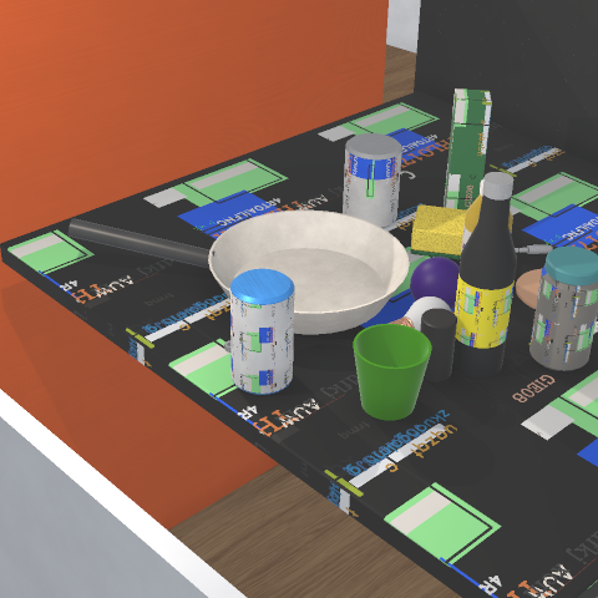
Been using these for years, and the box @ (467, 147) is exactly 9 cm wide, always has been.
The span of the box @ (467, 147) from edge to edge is 9 cm.
